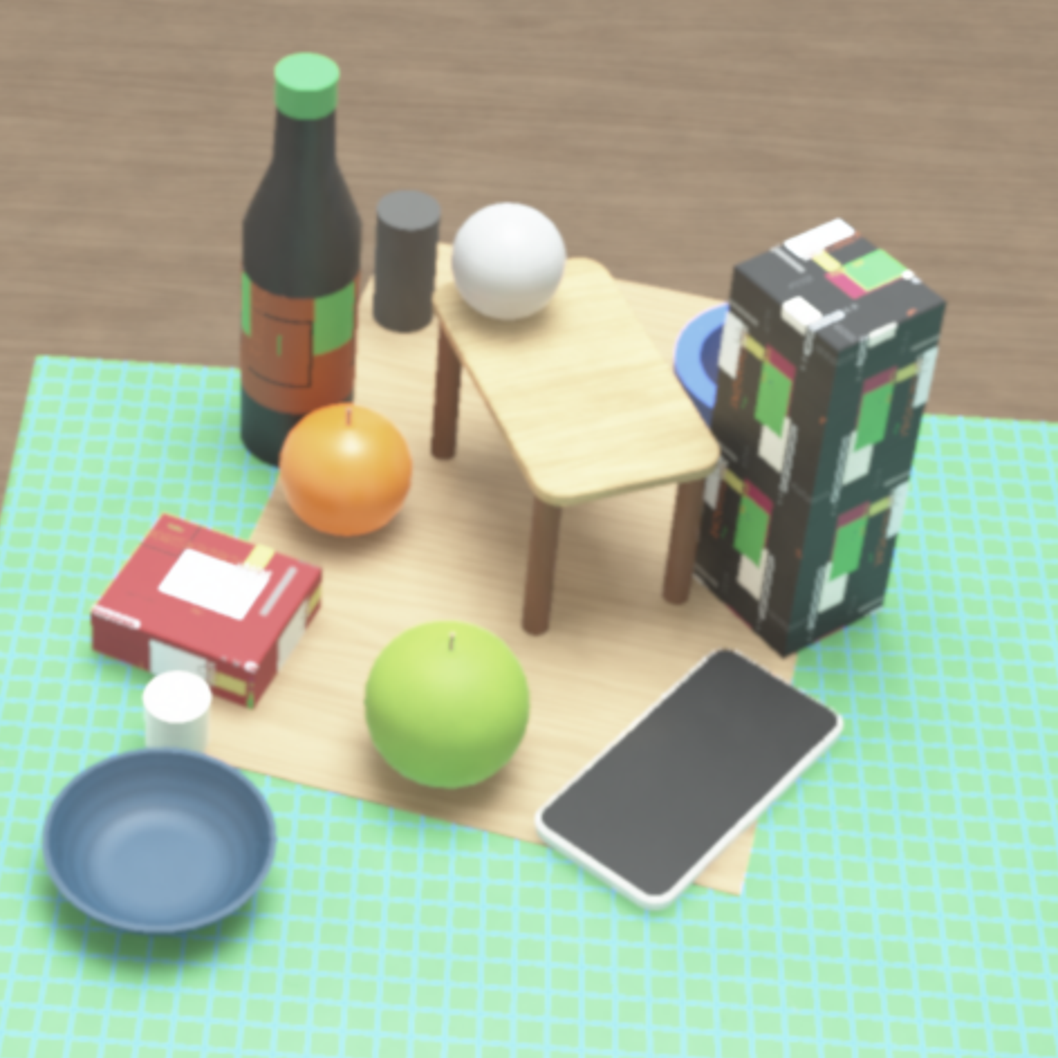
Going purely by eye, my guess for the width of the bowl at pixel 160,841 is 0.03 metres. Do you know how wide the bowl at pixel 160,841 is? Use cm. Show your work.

Depth ≈ 129.1 cm
Endpoints: (43, 826), (274, 855)
Apparent span = √((274 - 43)² + (855 - 826)²) = 233 px
Focal length ≈ 2900 px
True span = depth · apparent span / focal length = 129.1 · 233 / 2900 = 10.4 cm
